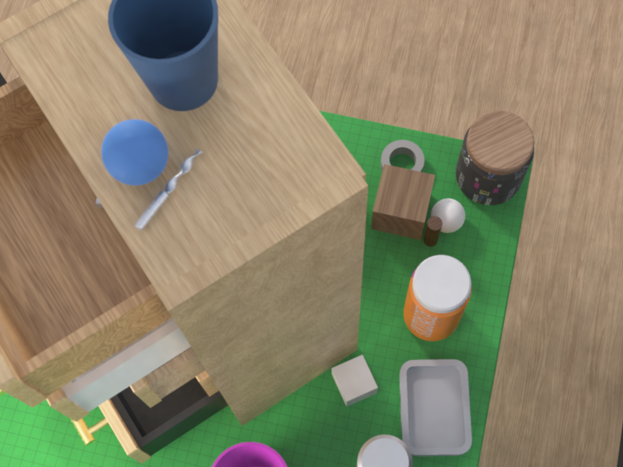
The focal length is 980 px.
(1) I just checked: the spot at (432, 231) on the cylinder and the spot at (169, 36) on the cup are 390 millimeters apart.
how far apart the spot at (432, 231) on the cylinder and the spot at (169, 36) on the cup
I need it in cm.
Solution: 39cm
